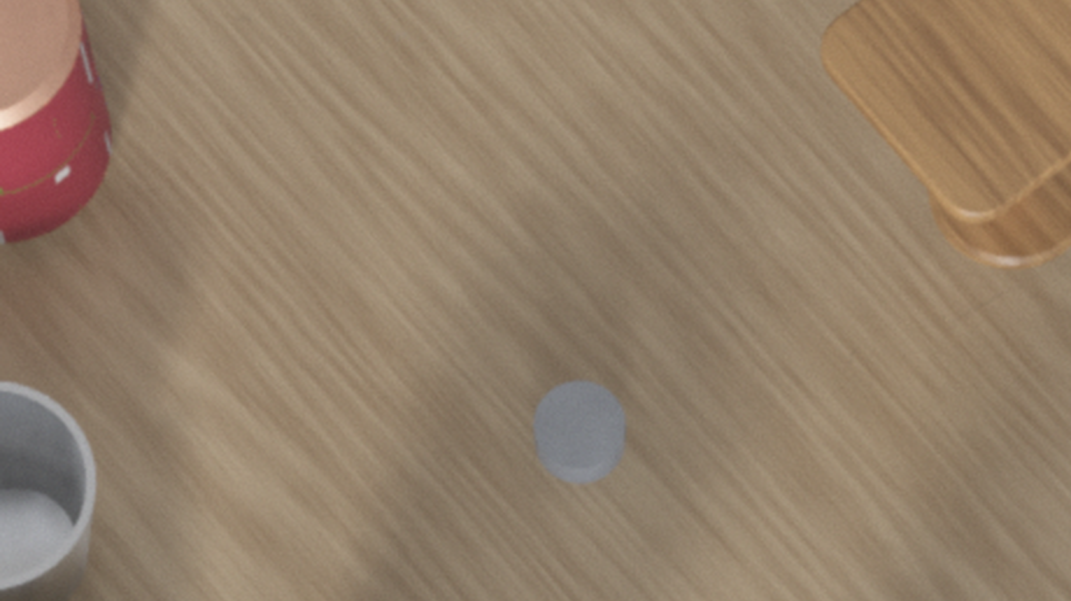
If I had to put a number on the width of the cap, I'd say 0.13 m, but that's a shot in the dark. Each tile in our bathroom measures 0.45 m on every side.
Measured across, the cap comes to 0.03 m.
